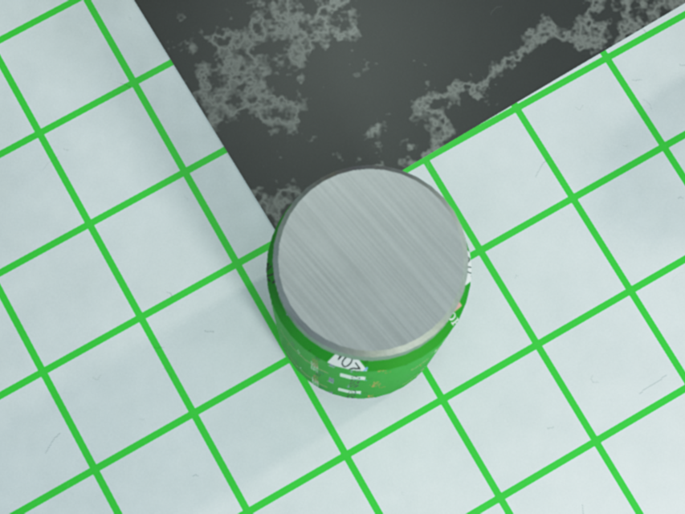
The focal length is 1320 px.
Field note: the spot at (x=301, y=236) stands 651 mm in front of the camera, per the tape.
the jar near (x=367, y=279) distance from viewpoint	647 mm.
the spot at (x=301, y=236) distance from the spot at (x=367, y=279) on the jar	39 mm.
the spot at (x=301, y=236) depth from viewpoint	651 mm.
